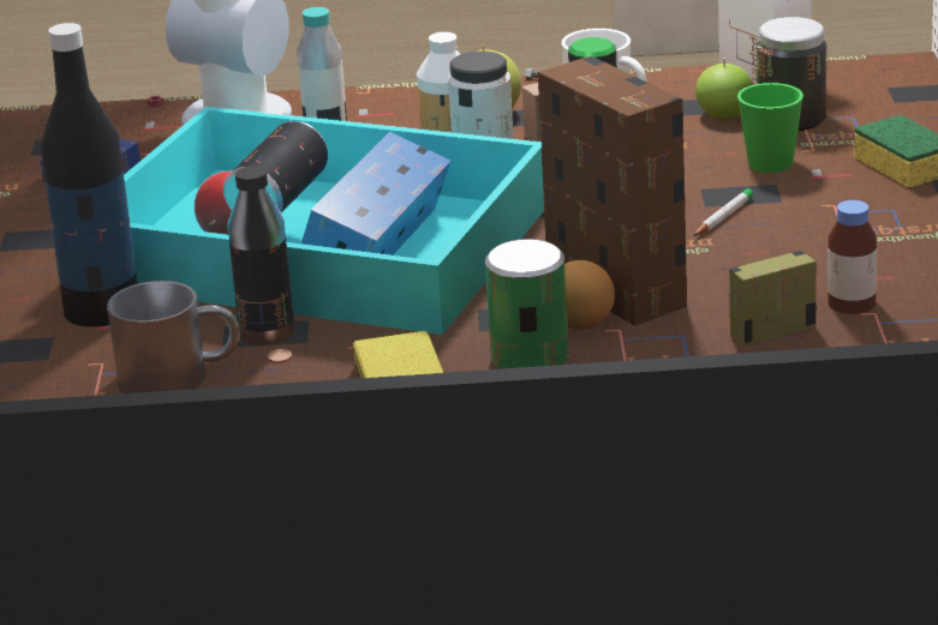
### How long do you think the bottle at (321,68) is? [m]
Approximately 0.13 meters.

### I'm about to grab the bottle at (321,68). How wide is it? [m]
About 0.05 meters.

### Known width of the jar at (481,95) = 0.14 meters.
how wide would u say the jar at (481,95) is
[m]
0.14 meters wide.

